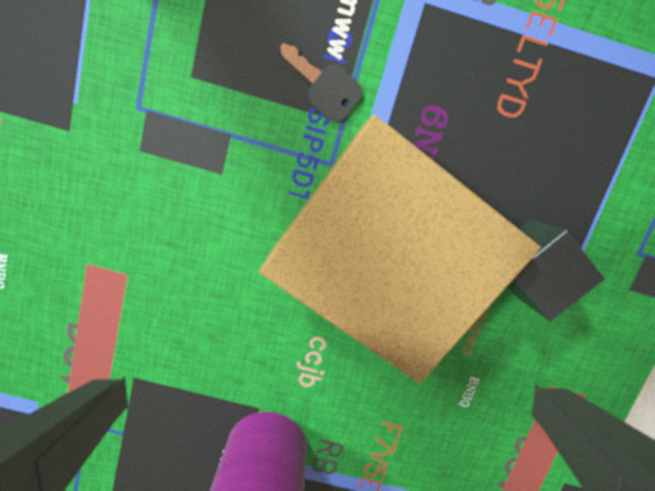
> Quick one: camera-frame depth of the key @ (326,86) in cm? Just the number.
18.3
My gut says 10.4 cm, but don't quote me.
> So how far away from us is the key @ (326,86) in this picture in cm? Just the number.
18.3
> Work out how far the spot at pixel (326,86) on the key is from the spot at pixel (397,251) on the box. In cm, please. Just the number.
8.9
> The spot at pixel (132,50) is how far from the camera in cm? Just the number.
18.2
